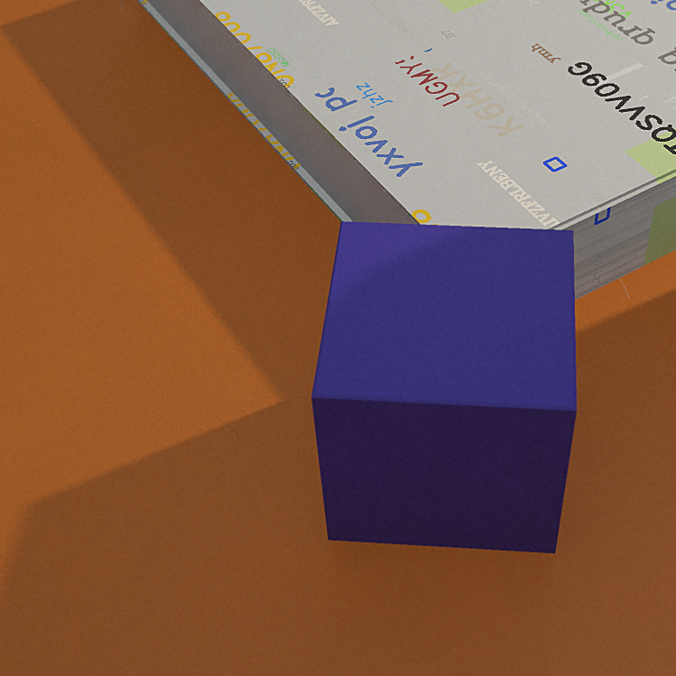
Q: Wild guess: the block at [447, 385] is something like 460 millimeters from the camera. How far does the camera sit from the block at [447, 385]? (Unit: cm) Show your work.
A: Physical size ≈ 4.4 cm
Edges: (314, 381), (576, 392)
Apparent size = sqrt((576 - 314)^2 + (392 - 381)^2) = 262 px
Focal length ≈ 1190 px
Depth = focal length * physical size / apparent size = 1190 * 4.4 / 262 = 20.0 cm
